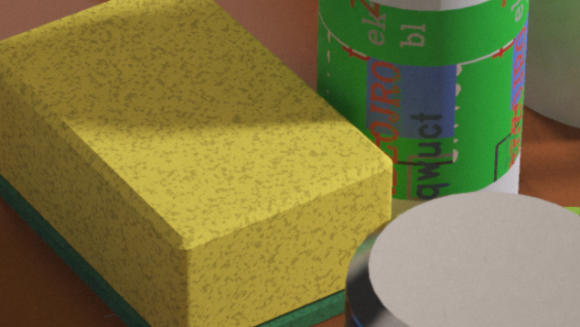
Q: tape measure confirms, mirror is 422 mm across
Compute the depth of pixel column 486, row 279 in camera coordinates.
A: Approximately 740 mm.
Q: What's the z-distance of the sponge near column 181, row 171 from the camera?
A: Somewhere near 919 mm.
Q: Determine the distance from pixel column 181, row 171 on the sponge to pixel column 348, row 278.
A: It's about 178 mm.
